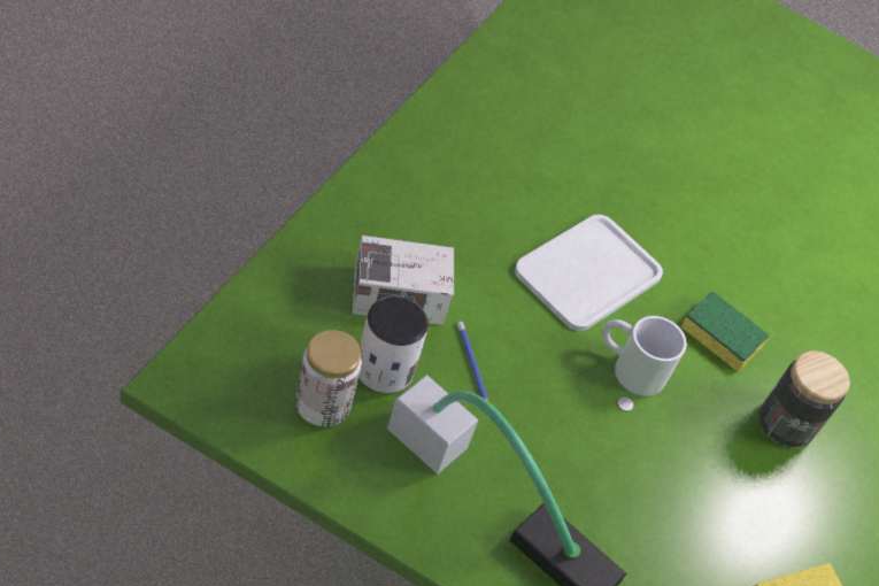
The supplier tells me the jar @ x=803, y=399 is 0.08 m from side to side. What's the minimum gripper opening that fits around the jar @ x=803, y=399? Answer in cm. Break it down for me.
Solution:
Physical size = 8.0 cm (your figure)
Answer: 8.0 cm
